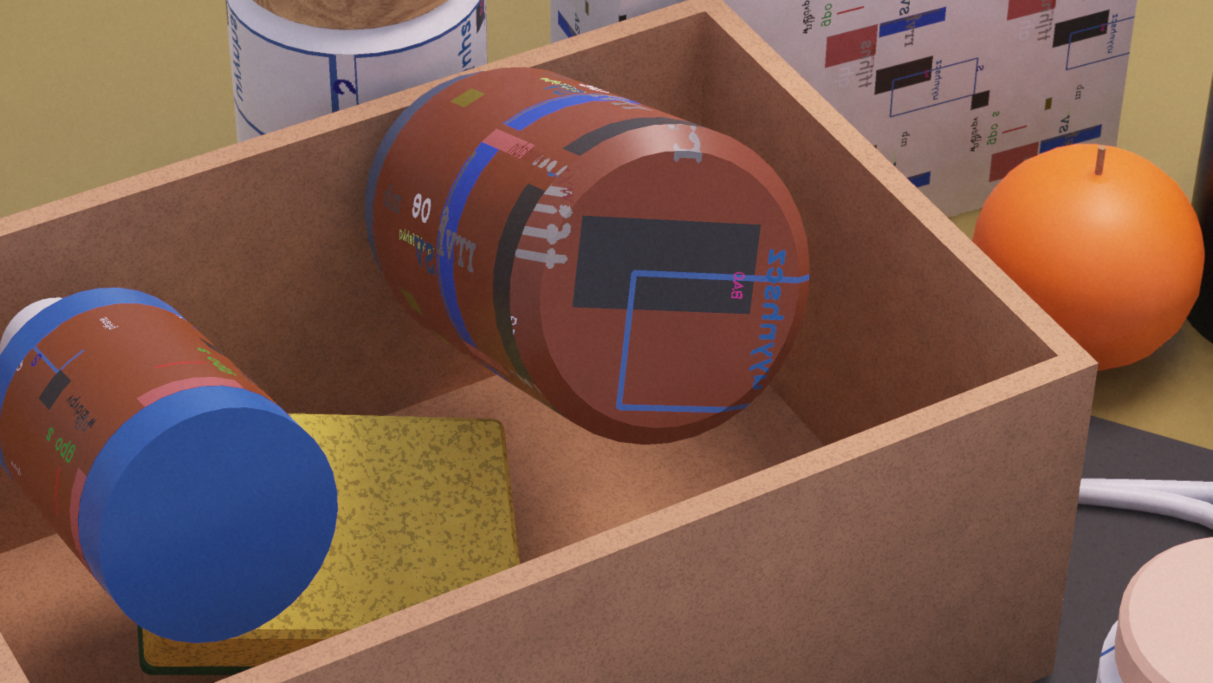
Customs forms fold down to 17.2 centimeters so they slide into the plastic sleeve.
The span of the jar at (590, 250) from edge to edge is 8.4 centimeters.
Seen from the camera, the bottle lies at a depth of 76.1 centimeters.
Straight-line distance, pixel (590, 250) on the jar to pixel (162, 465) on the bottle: 12.4 centimeters.
